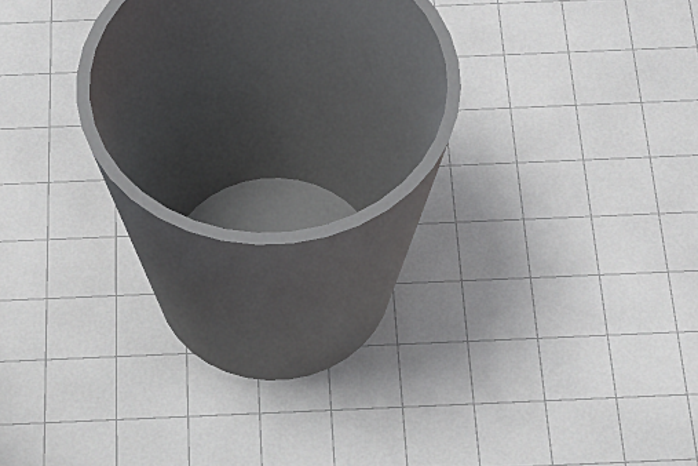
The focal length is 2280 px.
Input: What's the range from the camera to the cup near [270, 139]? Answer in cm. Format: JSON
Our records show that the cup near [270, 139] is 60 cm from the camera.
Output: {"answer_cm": 60}
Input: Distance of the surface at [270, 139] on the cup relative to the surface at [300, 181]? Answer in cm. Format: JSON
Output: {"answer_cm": 1.7}
